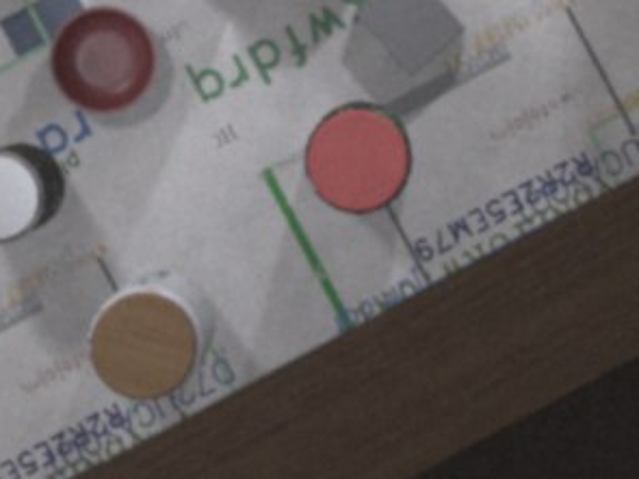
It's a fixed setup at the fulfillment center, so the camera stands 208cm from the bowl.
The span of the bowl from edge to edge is 9cm.
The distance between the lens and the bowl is 208cm.
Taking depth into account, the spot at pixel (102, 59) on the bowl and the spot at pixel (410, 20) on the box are 26cm apart.
